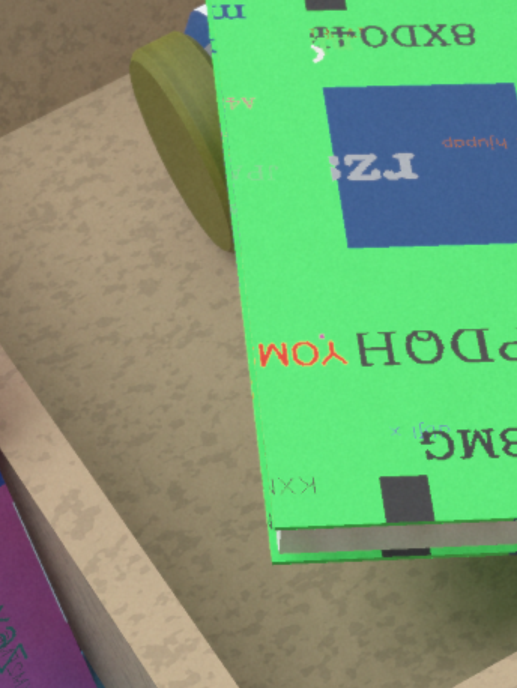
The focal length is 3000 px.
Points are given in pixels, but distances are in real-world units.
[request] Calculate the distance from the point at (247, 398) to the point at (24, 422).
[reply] ~0.113 meters.
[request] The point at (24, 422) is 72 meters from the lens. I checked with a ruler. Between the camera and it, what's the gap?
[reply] I think there's been a mix-up: it looks like 0.631 meters, not 72 meters.
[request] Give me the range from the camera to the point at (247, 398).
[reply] ~0.734 meters.
